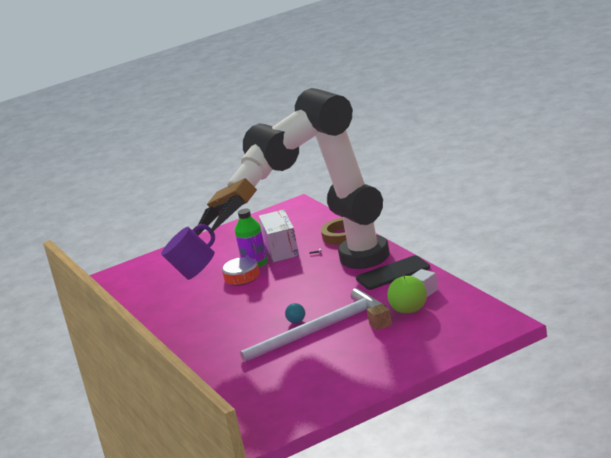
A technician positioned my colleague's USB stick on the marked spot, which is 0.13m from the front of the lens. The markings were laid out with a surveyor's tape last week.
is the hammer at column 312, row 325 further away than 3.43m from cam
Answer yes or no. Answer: No
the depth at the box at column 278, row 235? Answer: About 3.13m
